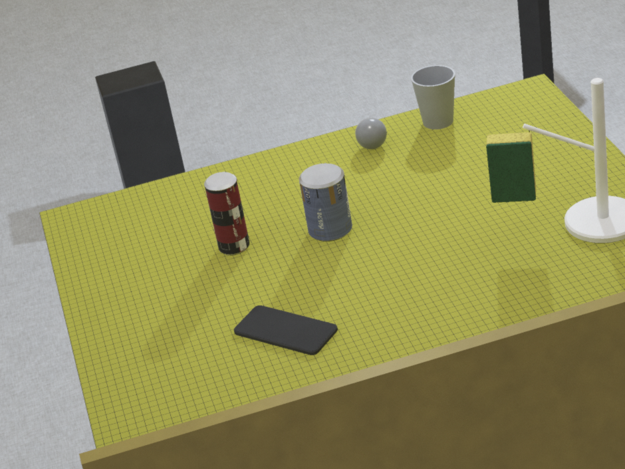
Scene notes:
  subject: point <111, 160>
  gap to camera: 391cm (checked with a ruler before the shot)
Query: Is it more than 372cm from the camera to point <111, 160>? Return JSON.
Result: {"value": true}
